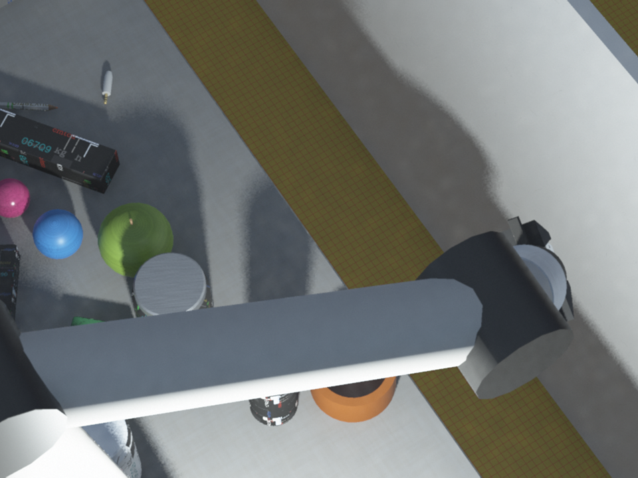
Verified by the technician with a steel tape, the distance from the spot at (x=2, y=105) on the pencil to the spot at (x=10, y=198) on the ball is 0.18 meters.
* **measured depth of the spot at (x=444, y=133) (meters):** 2.87
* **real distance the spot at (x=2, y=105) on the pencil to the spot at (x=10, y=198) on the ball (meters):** 0.18
